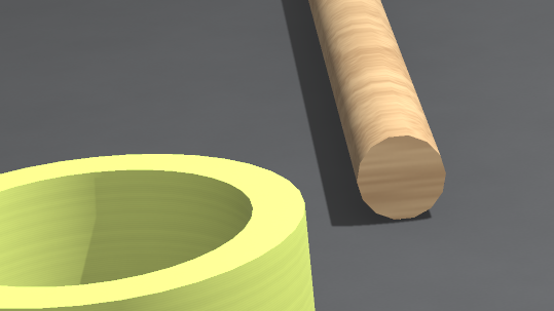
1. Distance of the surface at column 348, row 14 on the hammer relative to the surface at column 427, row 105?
The distance is about 1.7in.
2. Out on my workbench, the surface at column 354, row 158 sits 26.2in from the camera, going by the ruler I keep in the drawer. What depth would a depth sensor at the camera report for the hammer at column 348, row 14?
30.6in from the camera.
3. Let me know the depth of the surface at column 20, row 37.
That's 35in.
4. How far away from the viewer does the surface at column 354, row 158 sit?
It's 26.2in, as stated.
